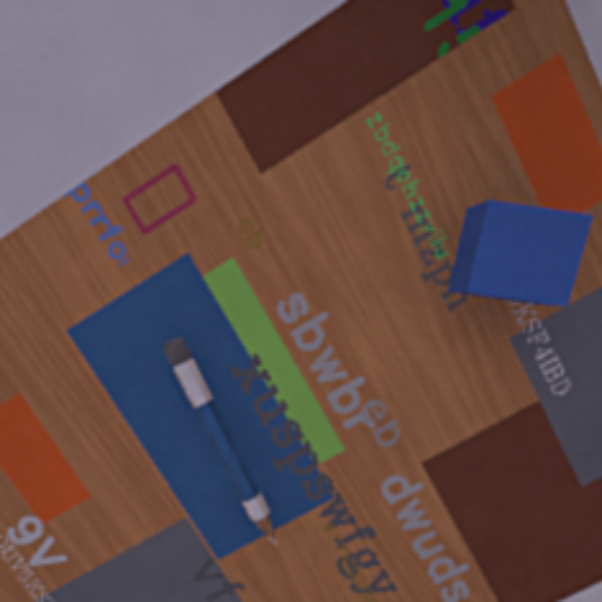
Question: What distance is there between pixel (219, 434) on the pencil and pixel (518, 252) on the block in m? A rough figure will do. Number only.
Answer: 0.13

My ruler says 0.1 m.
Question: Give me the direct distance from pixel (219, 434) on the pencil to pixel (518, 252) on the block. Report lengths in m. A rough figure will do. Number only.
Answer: 0.1

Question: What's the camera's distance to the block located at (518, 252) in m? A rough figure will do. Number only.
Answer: 0.16

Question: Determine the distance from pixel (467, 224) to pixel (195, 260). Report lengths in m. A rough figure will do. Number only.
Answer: 0.08

